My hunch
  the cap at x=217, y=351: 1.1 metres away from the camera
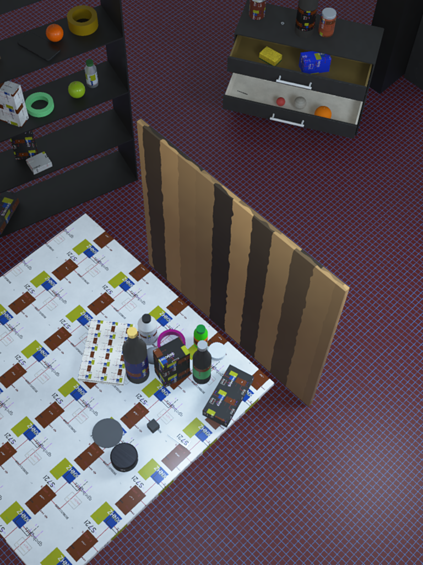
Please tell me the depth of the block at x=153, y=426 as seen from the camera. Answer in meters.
2.58 metres
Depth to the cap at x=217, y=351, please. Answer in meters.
2.72 metres
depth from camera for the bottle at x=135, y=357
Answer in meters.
2.52 metres
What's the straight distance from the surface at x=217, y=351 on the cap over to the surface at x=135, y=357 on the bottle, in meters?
0.33 metres
